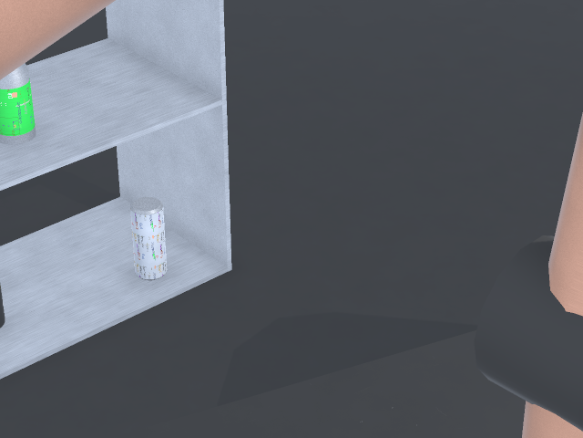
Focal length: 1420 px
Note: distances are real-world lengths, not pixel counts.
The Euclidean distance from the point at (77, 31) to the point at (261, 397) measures 221.6 cm.
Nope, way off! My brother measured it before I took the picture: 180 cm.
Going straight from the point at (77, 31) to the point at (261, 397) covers 180 cm.
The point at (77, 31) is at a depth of 261.7 cm.
